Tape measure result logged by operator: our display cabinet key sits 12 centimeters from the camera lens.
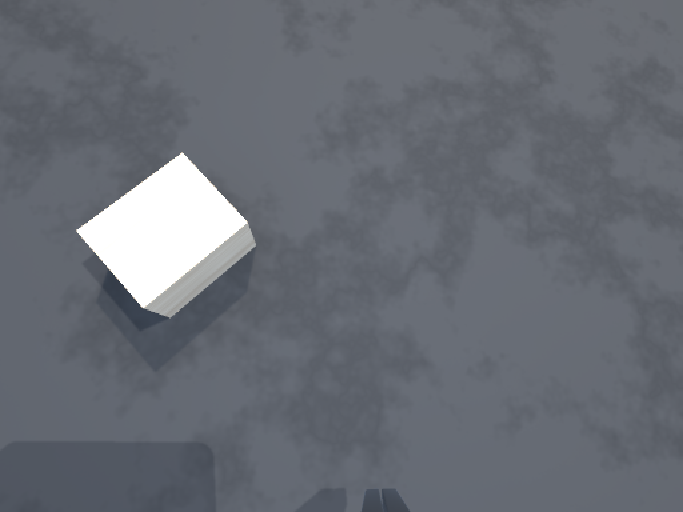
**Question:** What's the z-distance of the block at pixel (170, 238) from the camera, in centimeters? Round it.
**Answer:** The camera is 14 centimeters from the block at pixel (170, 238).

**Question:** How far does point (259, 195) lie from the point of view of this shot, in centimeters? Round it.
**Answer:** Roughly 17 centimeters.

